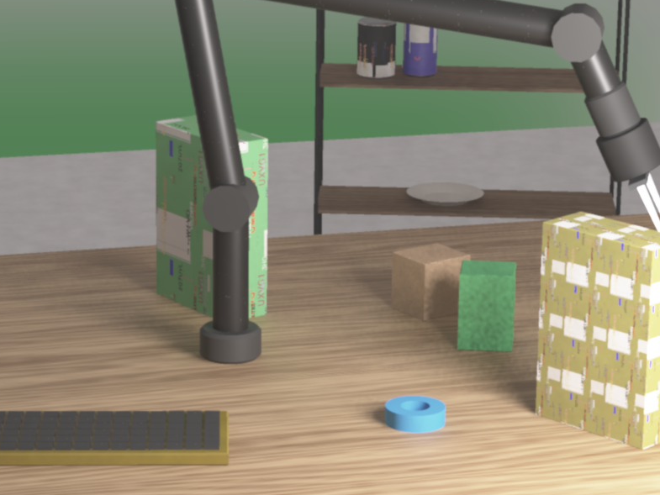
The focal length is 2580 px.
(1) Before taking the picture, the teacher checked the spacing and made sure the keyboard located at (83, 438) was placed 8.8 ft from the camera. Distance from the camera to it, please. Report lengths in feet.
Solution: It's 8.8 ft, as stated.
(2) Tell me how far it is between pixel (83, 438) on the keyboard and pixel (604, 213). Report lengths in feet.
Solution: 8.1 ft
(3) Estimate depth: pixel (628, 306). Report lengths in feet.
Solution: The depth is 8.8 ft.
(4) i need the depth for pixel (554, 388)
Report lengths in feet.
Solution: The depth is 9.2 ft.
